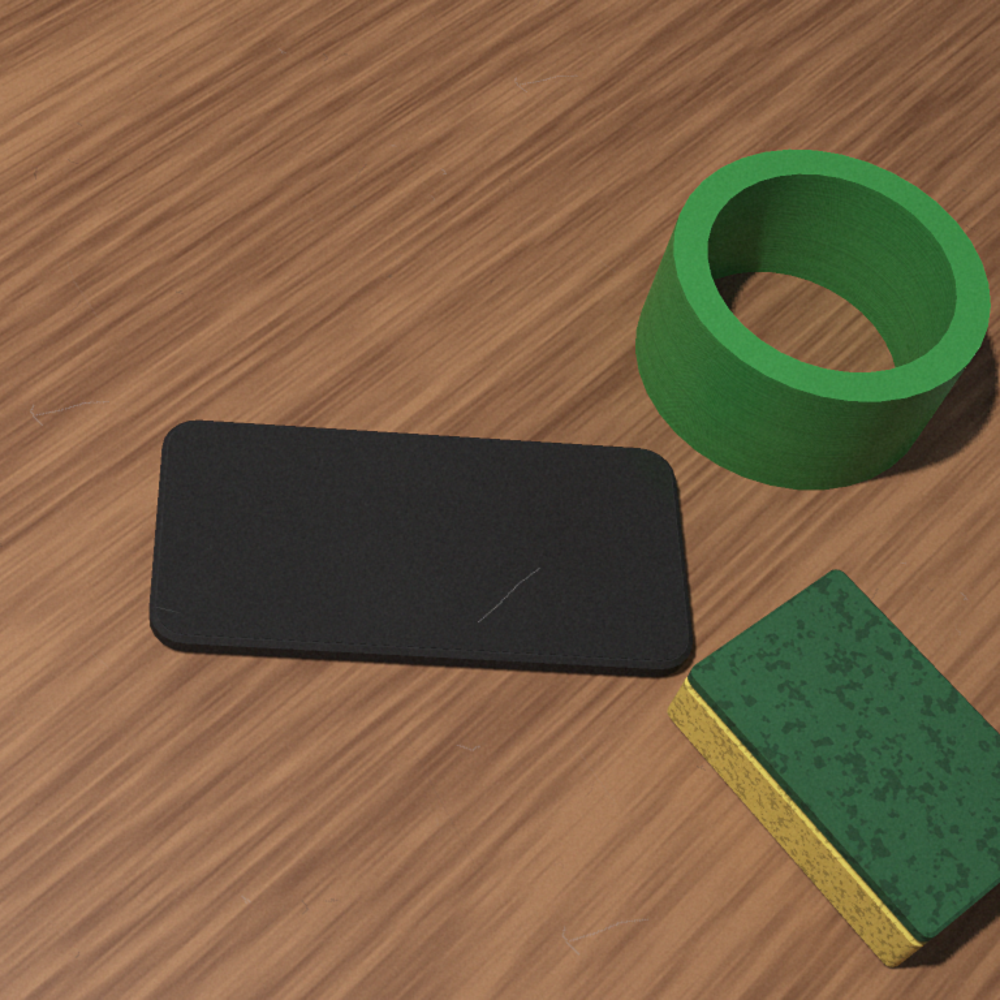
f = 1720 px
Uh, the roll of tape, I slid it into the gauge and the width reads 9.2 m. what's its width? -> I think there's been a mix-up: it looks like 9.2cm, not 9.2 m.
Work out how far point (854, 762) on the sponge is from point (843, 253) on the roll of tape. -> ~18.6cm
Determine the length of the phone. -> 15.5cm.
